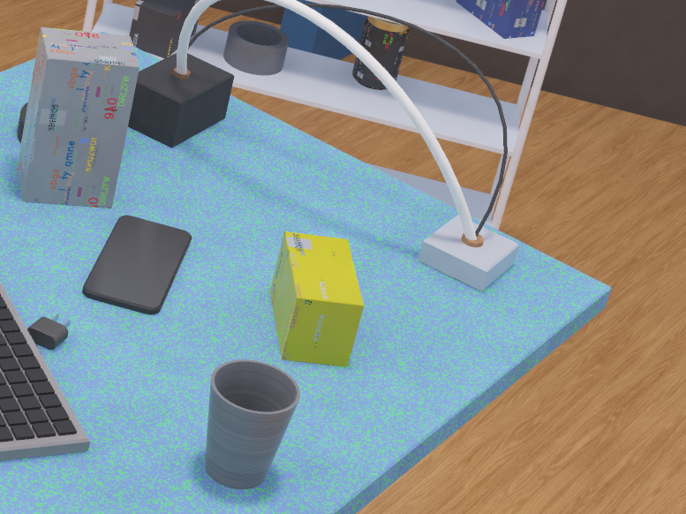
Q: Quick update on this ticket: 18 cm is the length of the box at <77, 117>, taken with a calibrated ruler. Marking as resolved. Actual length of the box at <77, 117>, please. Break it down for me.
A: Physical size = 18.0 cm (given)
There's nothing to calculate: the length is 18.0 cm.
